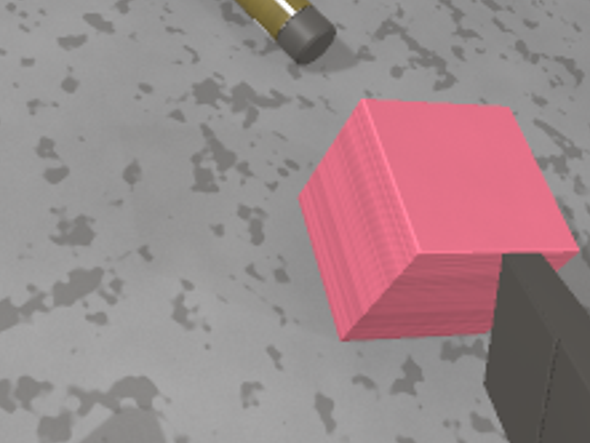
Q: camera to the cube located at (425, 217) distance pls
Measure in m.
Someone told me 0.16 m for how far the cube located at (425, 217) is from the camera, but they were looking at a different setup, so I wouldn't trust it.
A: 0.22 m
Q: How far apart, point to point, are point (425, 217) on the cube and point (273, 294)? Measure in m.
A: 0.05 m
